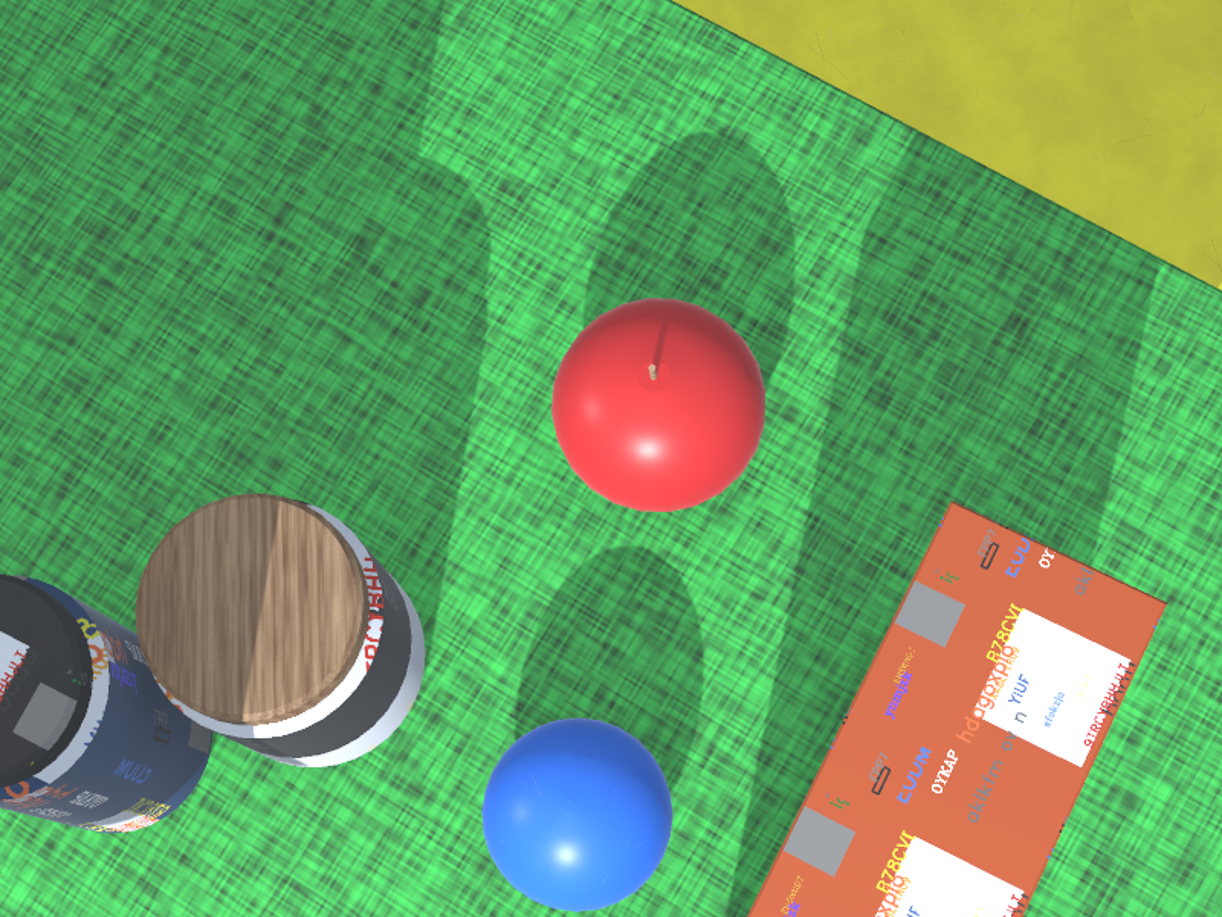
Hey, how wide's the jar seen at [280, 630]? 7.9 centimetres
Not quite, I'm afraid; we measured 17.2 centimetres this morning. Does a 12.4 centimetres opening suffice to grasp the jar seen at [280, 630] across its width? nope
